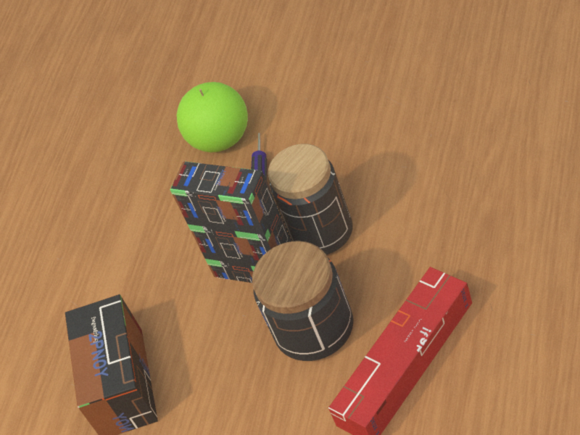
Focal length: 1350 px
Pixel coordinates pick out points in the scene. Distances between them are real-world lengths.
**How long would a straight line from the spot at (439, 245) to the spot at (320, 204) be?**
about 0.14 meters

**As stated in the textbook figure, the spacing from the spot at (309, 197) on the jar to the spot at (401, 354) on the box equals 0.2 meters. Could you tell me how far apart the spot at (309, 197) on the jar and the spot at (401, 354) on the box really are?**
0.2 meters

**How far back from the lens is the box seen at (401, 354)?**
about 1.39 meters

